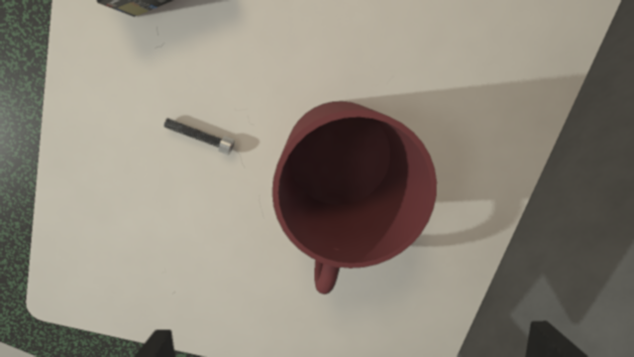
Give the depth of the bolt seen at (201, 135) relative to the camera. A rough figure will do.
24 cm
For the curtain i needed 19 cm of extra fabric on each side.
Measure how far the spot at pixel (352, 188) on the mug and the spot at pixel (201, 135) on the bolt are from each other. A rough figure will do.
11 cm
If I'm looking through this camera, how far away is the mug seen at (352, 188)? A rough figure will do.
26 cm
